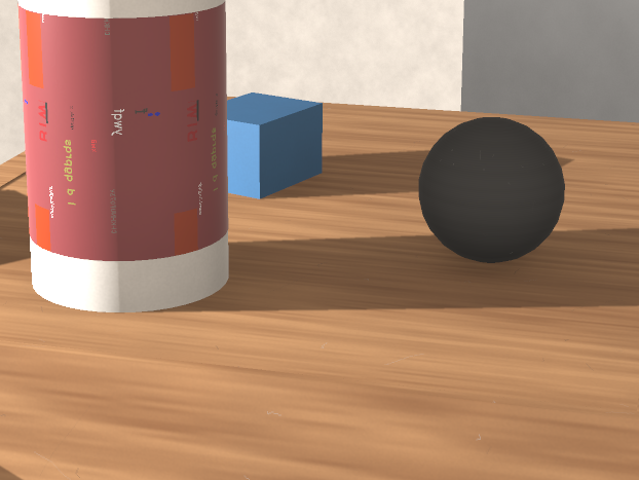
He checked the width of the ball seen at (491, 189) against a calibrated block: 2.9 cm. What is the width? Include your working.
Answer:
True size ~ 2.9 cm (given)
Answer: 2.9 cm
